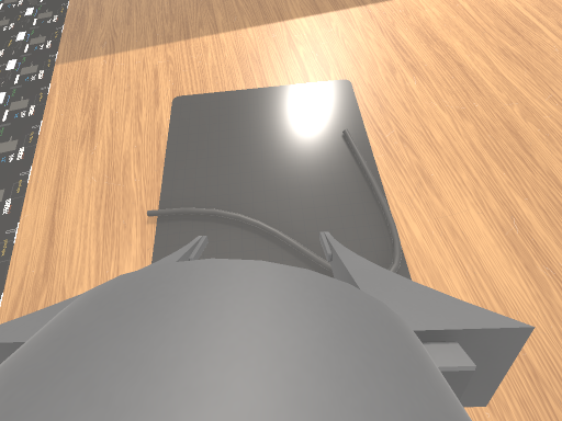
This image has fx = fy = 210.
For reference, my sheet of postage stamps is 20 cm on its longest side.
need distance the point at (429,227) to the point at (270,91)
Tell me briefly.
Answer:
Approximately 23.5 cm.
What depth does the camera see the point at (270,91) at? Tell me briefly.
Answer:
It's 27 cm away.
